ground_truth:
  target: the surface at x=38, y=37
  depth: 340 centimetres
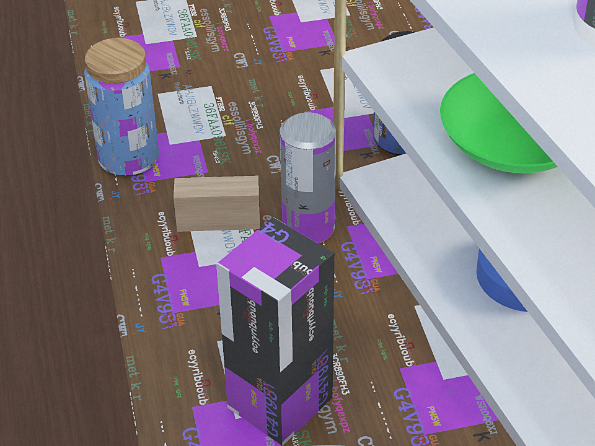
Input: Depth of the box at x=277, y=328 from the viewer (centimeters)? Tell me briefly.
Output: Depth: 119.6cm.
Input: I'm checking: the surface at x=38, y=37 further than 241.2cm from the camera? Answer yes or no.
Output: Yes
